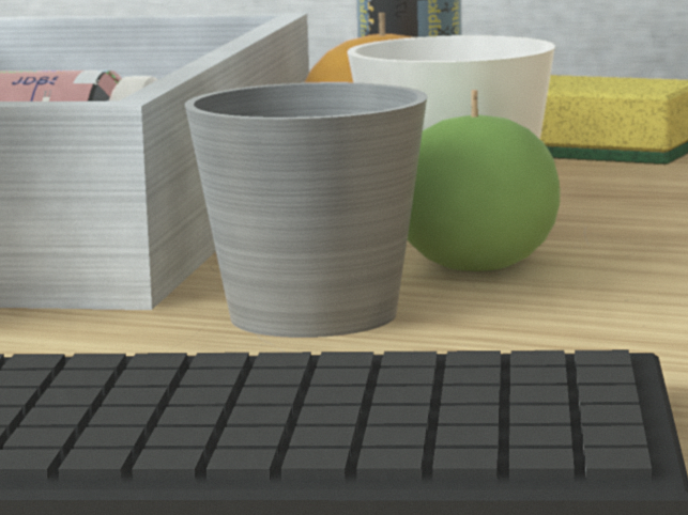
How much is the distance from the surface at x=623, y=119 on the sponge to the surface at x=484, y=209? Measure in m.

The segment joining the surface at x=623, y=119 on the sponge and the surface at x=484, y=209 has a length of 0.26 metres.

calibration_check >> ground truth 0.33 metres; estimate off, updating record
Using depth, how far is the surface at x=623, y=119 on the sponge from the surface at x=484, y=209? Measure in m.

The vector from the surface at x=623, y=119 on the sponge to the surface at x=484, y=209 has a length of 0.33 metres.

